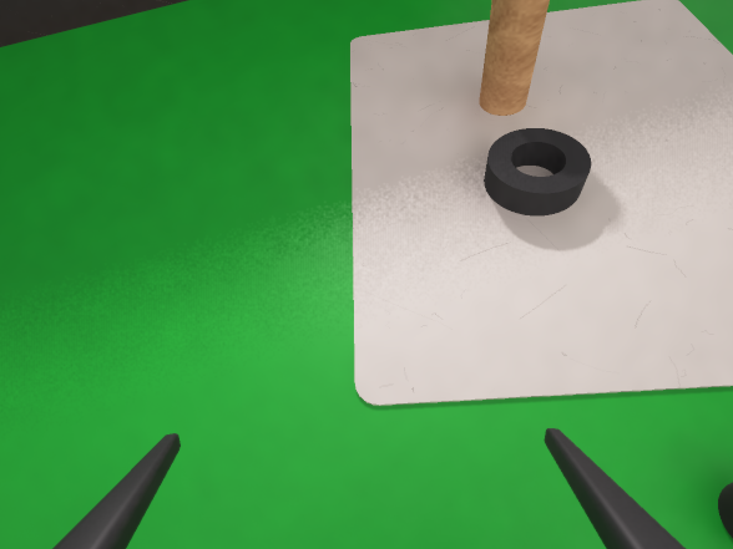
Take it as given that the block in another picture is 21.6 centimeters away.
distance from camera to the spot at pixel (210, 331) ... 24.2 centimeters
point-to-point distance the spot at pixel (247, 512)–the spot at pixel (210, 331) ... 9.8 centimeters
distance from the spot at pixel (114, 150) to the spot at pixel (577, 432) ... 38.4 centimeters
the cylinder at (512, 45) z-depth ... 28.2 centimeters
